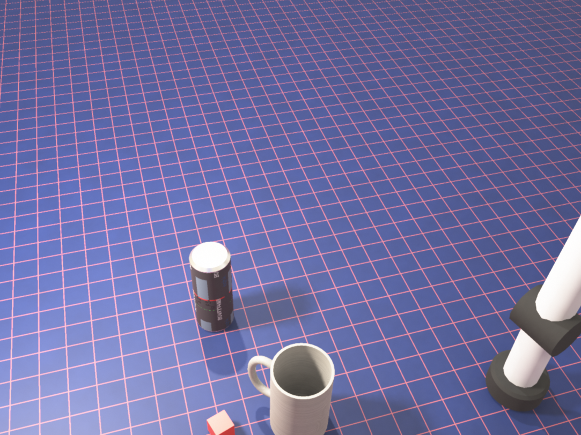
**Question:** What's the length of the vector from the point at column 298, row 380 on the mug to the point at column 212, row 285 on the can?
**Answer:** 161 mm

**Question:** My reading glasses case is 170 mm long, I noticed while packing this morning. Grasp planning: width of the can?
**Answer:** 51 mm

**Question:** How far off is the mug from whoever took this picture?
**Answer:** 790 mm

